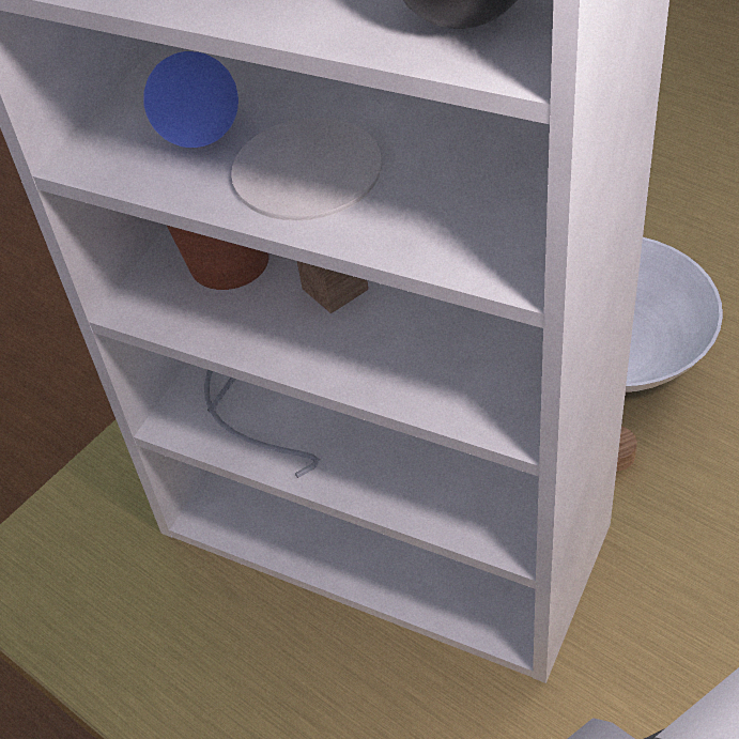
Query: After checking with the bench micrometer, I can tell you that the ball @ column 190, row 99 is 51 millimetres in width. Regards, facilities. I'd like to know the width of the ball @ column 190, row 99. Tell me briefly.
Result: It's 51 millimetres, as stated.
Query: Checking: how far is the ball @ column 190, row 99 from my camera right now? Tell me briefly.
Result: 637 millimetres from the camera.
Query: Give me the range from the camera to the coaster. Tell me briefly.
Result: That's 647 millimetres.
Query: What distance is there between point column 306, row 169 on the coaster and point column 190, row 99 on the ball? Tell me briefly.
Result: It comes to 72 millimetres.
